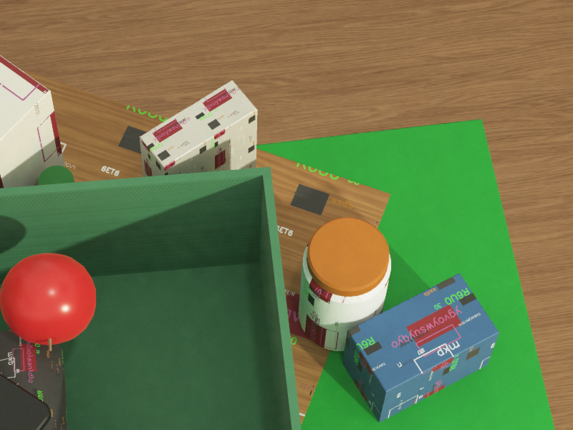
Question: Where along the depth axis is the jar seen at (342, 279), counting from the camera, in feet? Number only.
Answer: 4.4

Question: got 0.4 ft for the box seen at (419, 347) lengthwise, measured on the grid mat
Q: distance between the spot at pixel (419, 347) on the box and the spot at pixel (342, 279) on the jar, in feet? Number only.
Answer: 0.3

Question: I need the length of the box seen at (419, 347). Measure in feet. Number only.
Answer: 0.4

